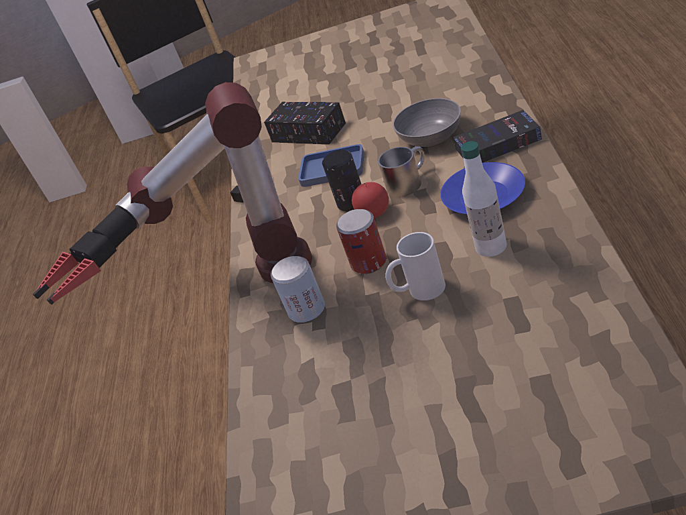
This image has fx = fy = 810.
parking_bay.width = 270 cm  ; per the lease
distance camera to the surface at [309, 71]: 234 cm
